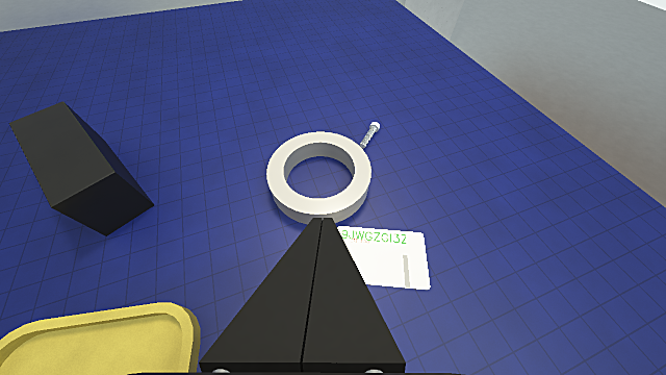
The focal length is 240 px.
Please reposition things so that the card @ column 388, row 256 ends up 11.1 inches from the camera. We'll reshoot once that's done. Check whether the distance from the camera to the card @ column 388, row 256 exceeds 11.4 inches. No.
